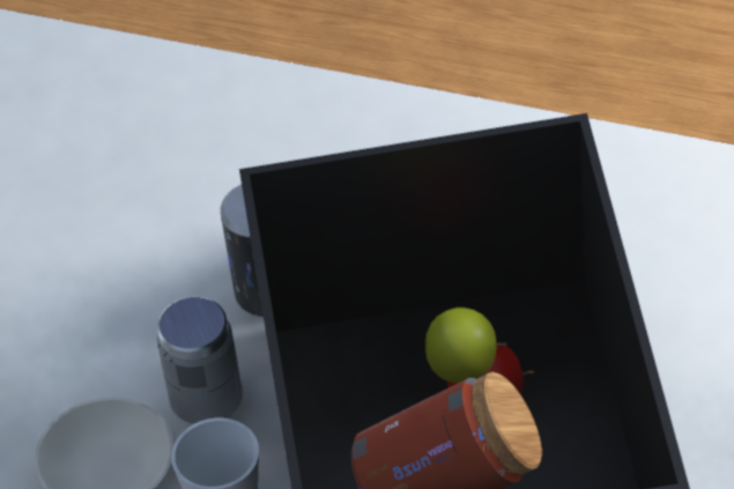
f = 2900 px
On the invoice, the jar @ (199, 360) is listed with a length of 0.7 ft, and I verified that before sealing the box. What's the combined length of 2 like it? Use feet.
1.4 ft
